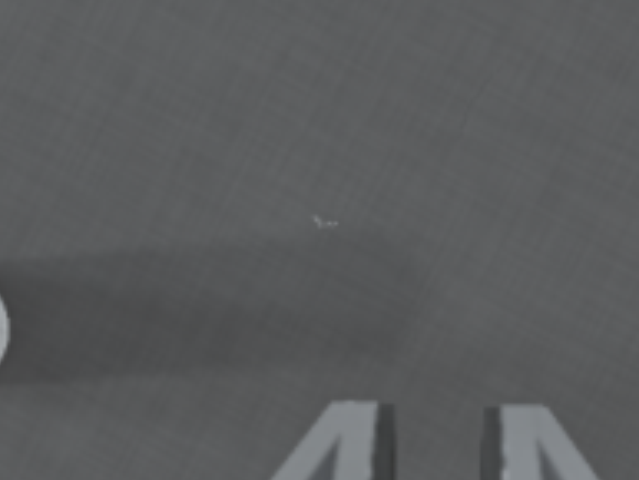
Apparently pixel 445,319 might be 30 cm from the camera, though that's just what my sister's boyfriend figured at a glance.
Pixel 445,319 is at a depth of 32 cm.
